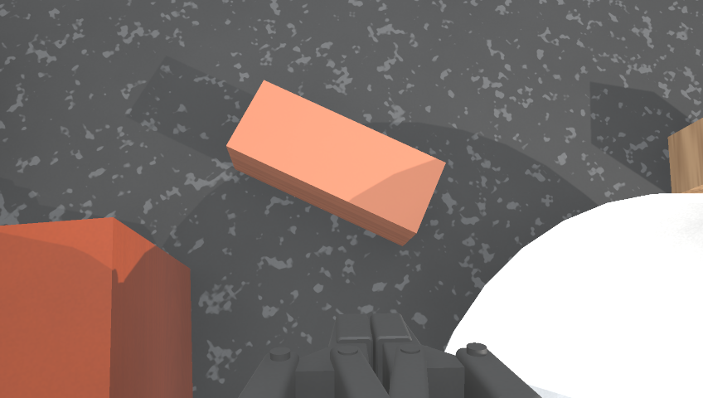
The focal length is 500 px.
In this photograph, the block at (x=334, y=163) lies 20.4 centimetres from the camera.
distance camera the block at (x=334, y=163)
20.4 centimetres
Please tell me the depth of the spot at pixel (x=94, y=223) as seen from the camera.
12.5 centimetres
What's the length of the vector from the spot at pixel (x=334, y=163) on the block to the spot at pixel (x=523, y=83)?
11.7 centimetres
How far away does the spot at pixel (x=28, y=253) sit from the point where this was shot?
12.2 centimetres
